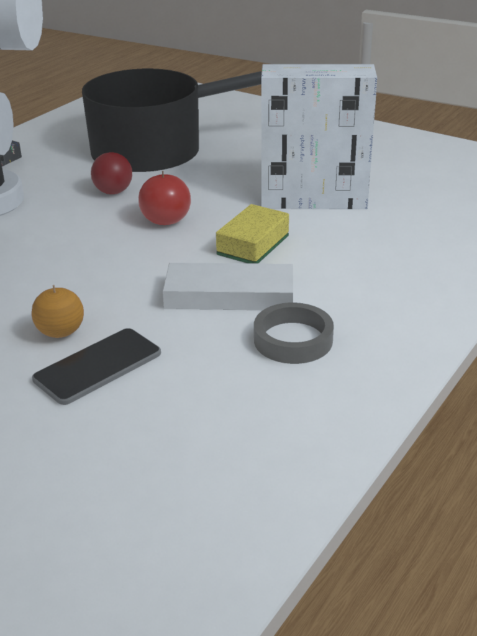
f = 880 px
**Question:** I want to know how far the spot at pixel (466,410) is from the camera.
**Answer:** 91.2 inches

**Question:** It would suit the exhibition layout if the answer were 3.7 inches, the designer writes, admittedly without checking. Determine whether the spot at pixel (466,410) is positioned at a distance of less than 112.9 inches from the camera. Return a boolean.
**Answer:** True

